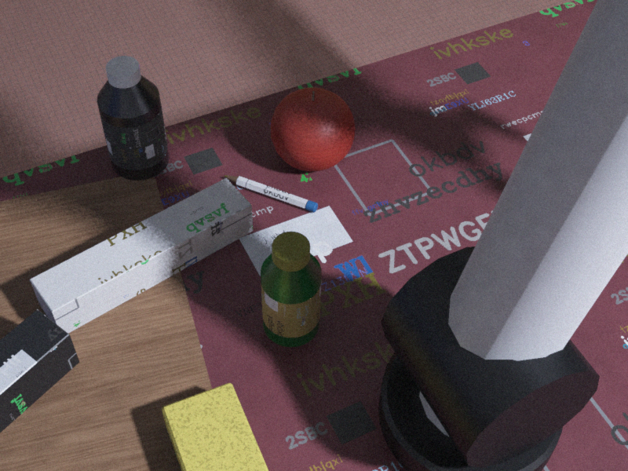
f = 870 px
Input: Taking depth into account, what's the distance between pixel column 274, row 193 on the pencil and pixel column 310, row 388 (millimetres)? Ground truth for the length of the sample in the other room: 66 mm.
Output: I'd say 212 mm.
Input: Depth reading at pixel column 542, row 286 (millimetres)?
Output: Depth: 523 mm.
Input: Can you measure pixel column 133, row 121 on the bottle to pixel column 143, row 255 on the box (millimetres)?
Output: About 133 mm apart.
